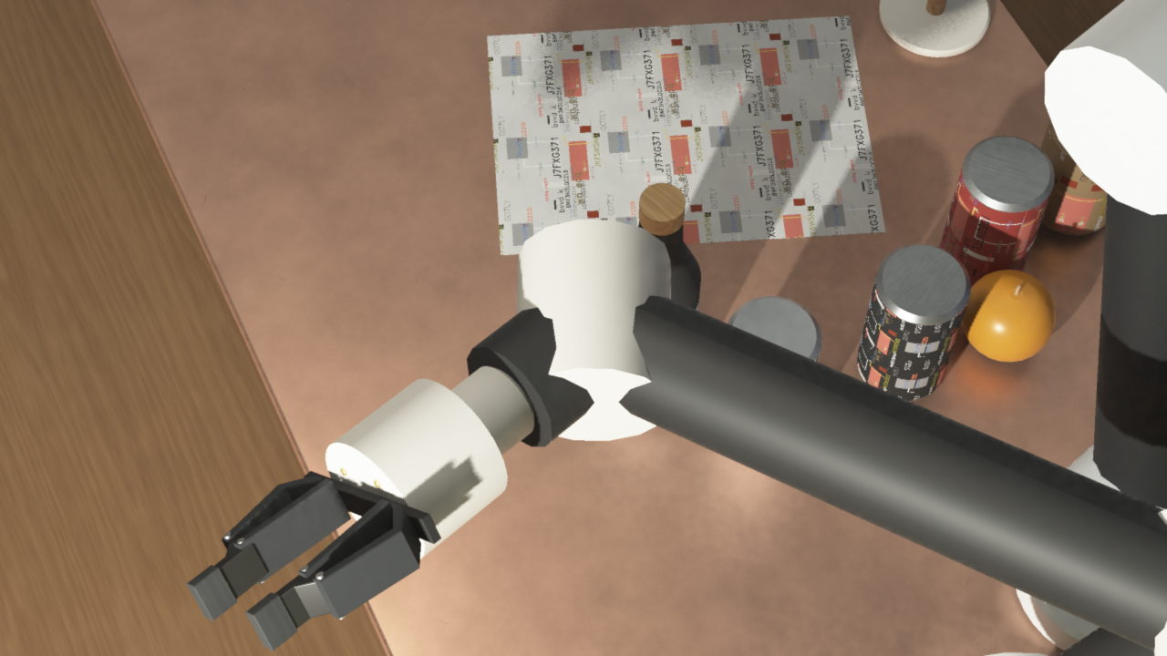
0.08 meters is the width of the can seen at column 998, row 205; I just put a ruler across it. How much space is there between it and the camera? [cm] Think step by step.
Actual size = 8.0 cm (as stated)
Opposite edges: (953, 200), (1039, 225)
Size in pixels = √((1039 - 953)² + (225 - 200)²) = 90 px
Focal length ≈ 2120 px
Depth = focal length · actual size / size in pixels = 2120 · 8.0 / 90 = 188.4 cm
